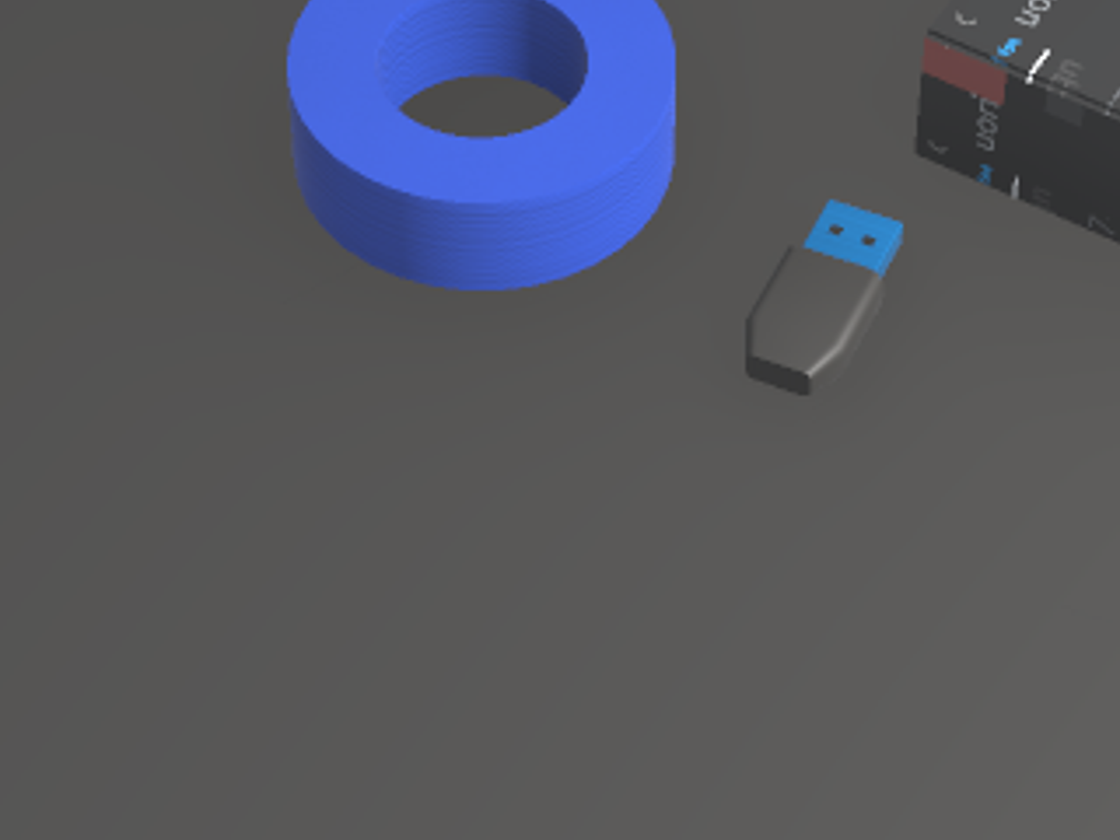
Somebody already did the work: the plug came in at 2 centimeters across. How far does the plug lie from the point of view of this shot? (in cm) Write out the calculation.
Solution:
Actual size = 2.0 cm (your figure)
Edges: (776, 272), (871, 325)
Size in pixels = √((871 − 776)² + (325 − 272)²) = 109 px
Focal length ≈ 4350 px
Distance = focal length × actual size ÷ size in pixels = 4350 × 2.0 ÷ 109 = 79.8 cm
